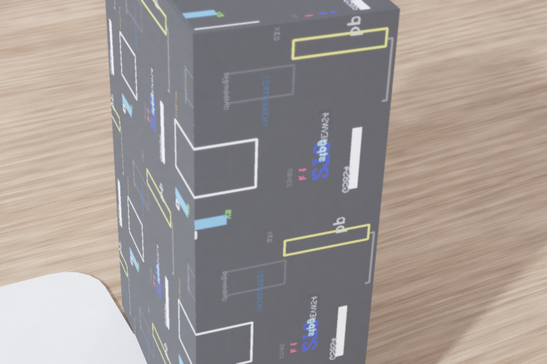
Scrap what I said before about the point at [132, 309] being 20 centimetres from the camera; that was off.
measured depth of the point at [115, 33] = 35 centimetres
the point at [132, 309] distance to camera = 40 centimetres
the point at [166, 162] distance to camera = 31 centimetres
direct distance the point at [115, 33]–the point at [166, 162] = 6 centimetres
